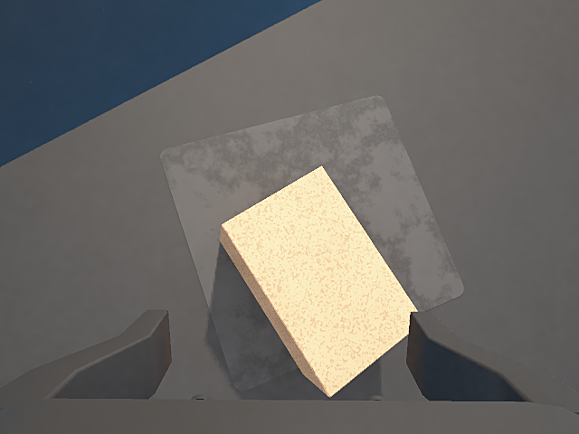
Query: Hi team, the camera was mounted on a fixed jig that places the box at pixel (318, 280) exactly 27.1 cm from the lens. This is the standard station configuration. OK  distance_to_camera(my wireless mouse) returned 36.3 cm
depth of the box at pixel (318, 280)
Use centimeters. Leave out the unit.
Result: 27.1
